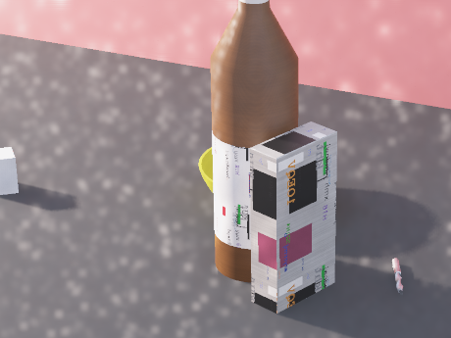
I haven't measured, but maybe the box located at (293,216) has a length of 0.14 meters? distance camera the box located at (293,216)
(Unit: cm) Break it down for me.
Physical size ≈ 18.1 cm
Edges: (293, 129), (293, 304)
Size in pixels = 304 − 129 = 175 px
Focal length ≈ 1690 px
Depth = focal length × physical size / size in pixels = 1690 × 18.1 / 175 = 174.8 cm
